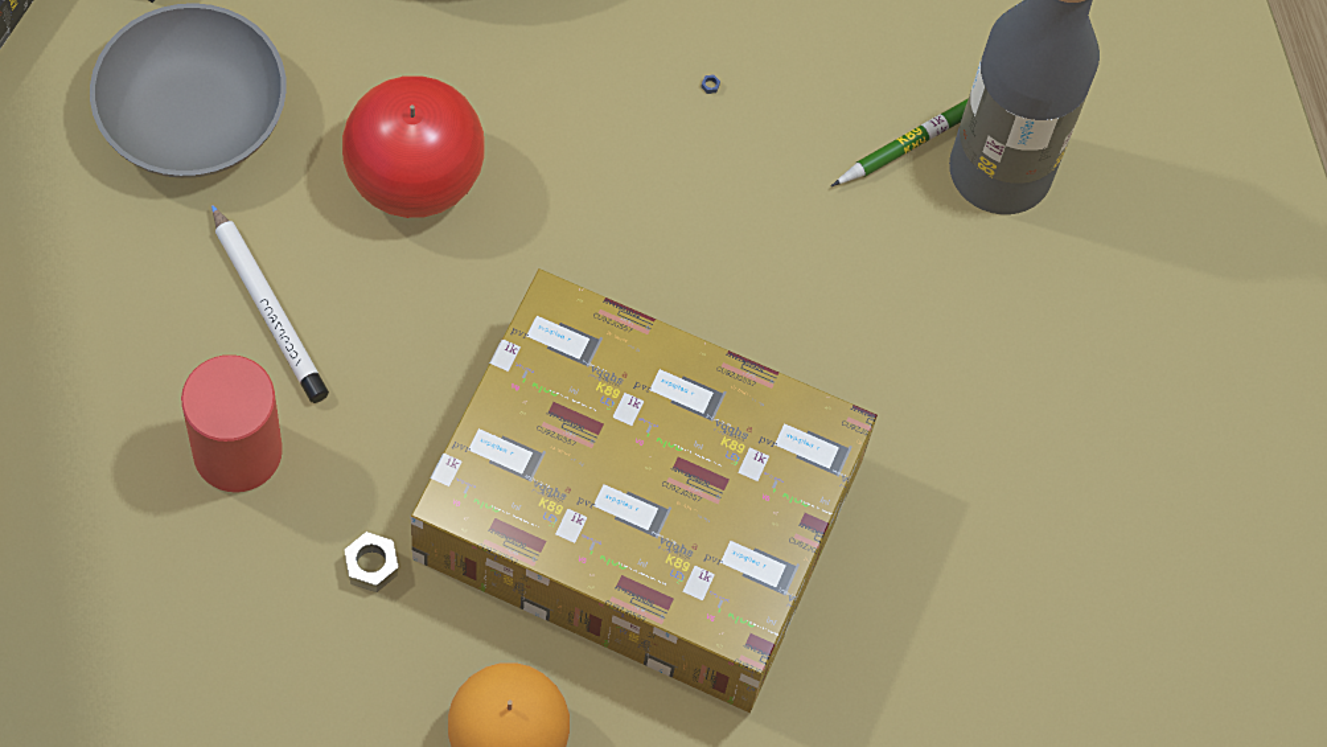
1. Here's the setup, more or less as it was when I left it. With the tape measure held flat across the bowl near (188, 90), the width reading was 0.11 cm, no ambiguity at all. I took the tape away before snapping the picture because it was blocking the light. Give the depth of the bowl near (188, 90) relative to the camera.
It's roughly 1.71 m from the lens.
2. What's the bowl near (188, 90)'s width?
About 0.11 m, going by the photo. Is 0.11 cm a typo?
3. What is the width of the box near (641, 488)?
Probably around 0.2 m.
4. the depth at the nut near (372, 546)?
Roughly 1.58 m.
